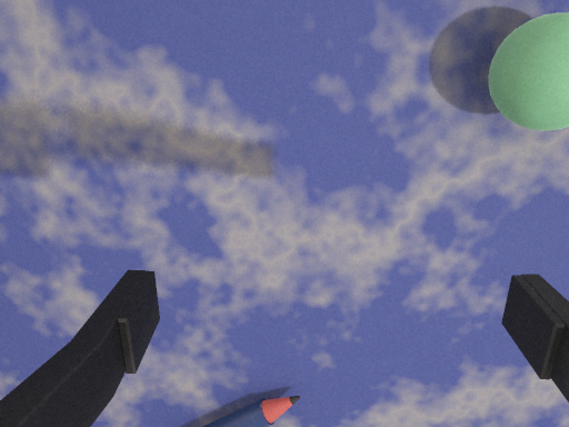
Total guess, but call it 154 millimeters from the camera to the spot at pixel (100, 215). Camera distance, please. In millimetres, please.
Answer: 209
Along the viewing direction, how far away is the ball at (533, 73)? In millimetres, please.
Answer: 151
